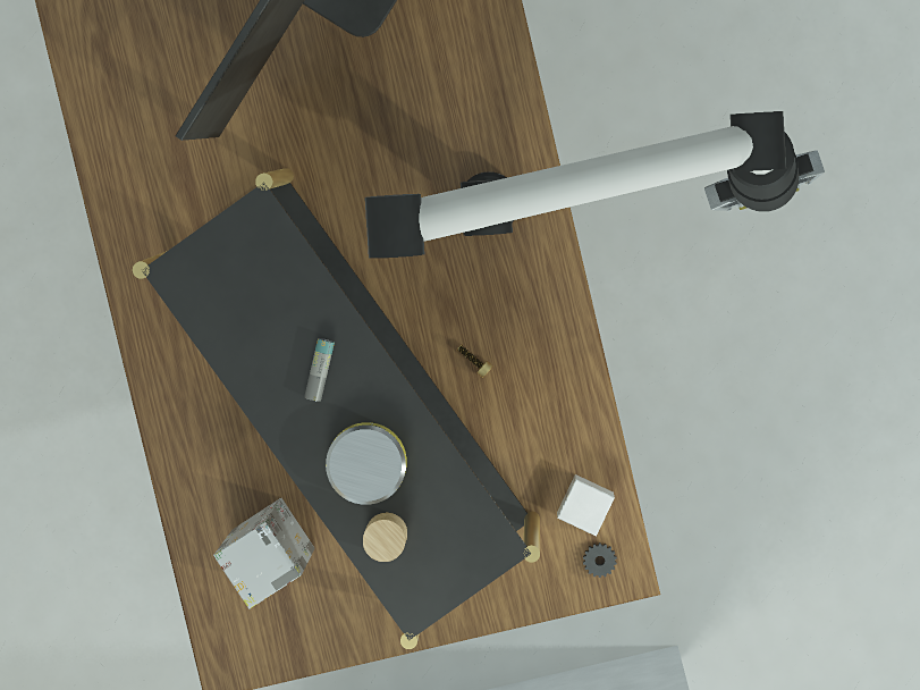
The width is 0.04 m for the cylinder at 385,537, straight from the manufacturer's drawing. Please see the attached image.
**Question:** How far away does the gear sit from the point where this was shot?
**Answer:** Approx. 3.03 m.

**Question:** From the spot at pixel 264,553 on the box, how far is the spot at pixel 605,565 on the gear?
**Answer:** Approx. 0.37 m.

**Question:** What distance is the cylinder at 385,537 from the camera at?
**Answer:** Approx. 2.75 m.

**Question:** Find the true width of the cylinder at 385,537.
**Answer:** 0.04 m.

